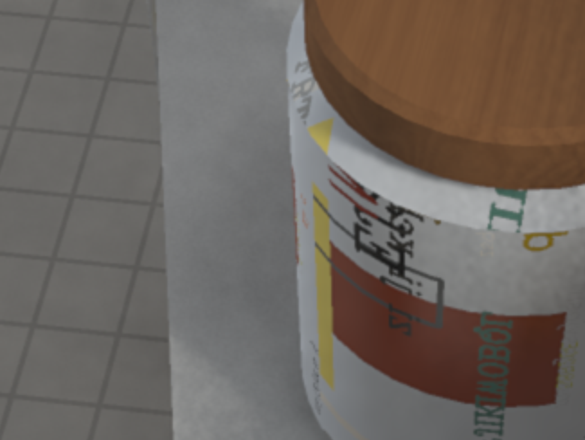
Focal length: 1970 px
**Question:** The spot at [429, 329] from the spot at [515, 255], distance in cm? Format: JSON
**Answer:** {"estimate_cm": 2.9}

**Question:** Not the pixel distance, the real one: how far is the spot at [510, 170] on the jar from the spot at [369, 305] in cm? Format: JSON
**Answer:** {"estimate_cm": 5.1}

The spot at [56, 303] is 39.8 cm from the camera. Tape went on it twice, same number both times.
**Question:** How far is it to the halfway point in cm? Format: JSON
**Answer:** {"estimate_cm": 19.9}

